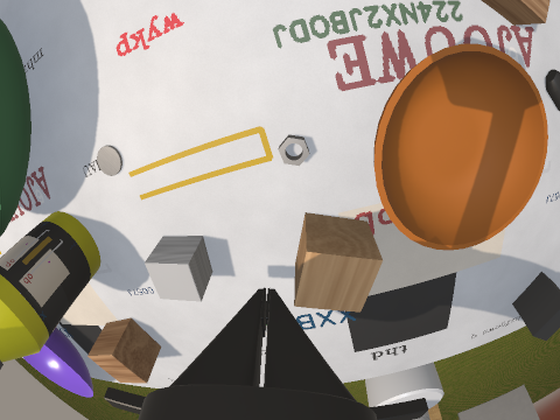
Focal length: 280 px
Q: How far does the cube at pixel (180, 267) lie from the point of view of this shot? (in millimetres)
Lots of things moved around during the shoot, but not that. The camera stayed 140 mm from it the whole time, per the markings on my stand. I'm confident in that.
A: 140 mm.
